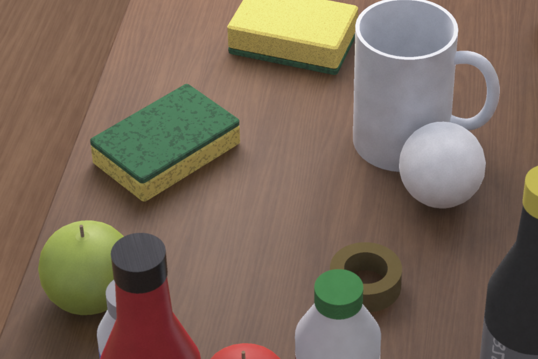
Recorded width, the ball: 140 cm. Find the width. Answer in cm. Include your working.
140 cm can't be right, so I'll go by the picture.
Depth ≈ 117.8 cm
Edges: (399, 165), (485, 165)
Size in the image = 485 - 399 = 86 px
Focal length ≈ 1540 px
Physical size = depth * size in the image / focal length = 117.8 * 86 / 1540 = 6.6 cm
